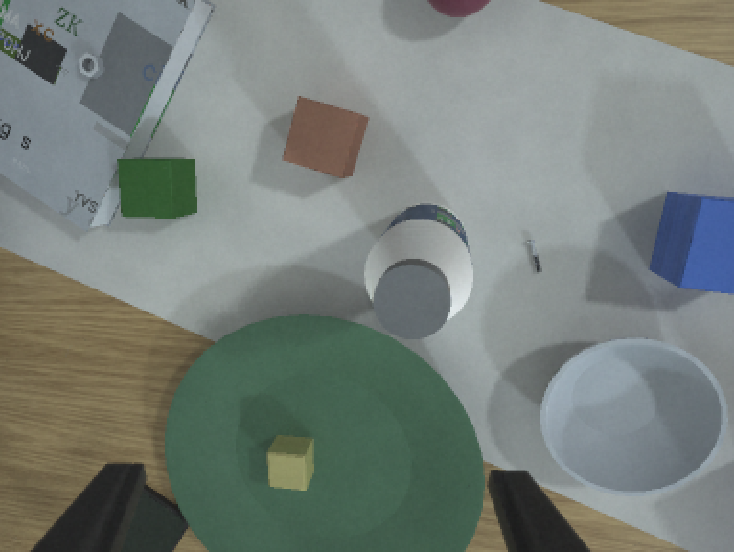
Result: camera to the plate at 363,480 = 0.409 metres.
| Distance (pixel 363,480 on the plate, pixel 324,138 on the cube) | 0.244 metres |
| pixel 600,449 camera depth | 0.372 metres |
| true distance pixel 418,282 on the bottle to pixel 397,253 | 0.028 metres |
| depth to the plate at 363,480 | 0.409 metres |
